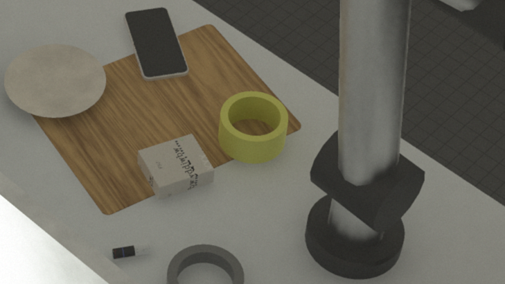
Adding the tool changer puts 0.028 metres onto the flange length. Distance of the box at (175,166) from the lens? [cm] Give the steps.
Real span ≈ 9.0 cm
Endpoints: (144, 176), (205, 156)
Span in pixels = sqrt((205 - 144)^2 + (176 - 156)^2) = 64 px
Focal length ≈ 1410 px
Distance from the camera = focal length * real span / span in pixels = 1410 * 9.0 / 64 = 198.3 cm
